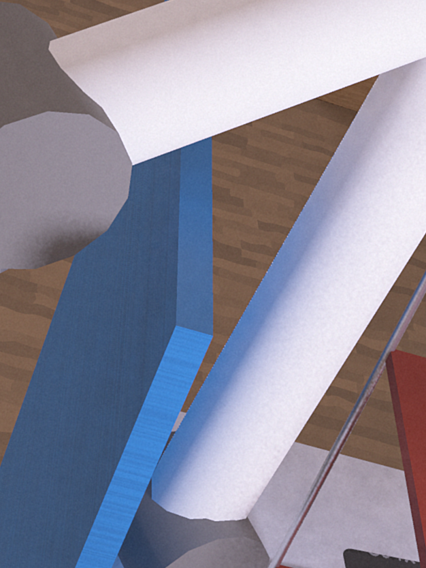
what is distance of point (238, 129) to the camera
3.63m
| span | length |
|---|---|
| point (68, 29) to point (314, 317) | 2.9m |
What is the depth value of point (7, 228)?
0.76m
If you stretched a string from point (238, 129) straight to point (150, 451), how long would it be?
2.89m
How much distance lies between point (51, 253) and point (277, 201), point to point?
2.63m
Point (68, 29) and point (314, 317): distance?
2.9m
